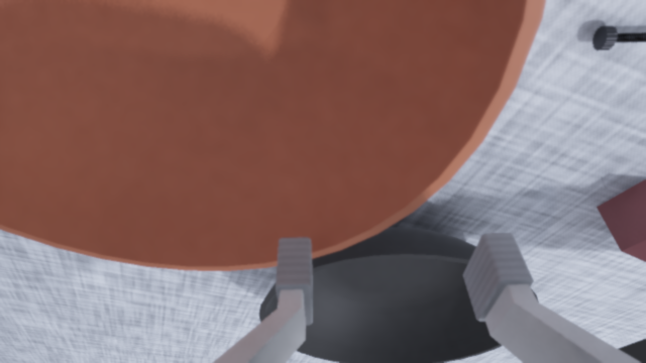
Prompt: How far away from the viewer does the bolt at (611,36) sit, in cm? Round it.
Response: 12 cm

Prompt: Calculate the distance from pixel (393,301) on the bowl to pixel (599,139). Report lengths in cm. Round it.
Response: 15 cm

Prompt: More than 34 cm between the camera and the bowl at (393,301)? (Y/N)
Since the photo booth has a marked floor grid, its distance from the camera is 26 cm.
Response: N

